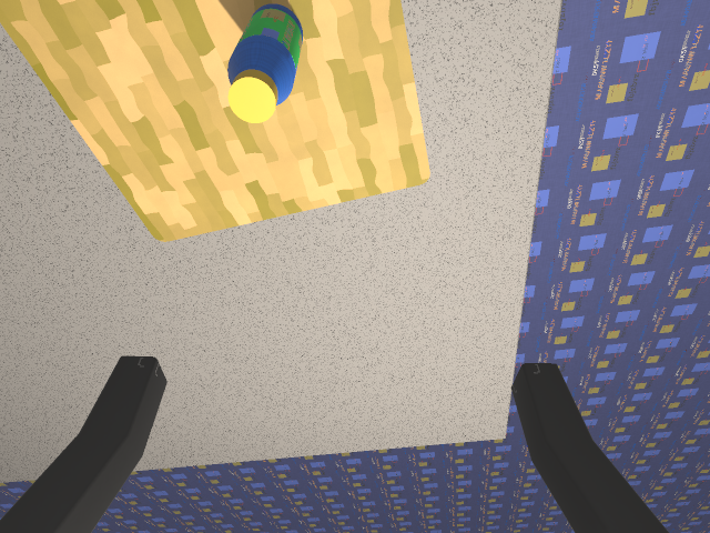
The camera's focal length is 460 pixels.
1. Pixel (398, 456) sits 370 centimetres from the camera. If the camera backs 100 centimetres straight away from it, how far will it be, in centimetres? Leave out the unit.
470
